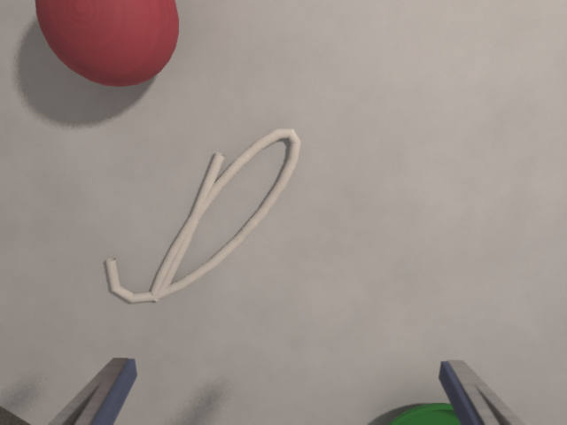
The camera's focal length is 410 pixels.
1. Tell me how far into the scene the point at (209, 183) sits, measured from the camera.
22.3 cm
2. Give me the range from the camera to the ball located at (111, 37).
15.5 cm
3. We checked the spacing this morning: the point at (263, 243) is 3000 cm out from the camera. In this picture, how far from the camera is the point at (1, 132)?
22 cm
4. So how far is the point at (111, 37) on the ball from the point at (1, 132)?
11.1 cm
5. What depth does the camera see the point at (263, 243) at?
That 3000 cm doesn't fit this picture. I'd estimate 24 cm.
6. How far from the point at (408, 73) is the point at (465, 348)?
17.6 cm
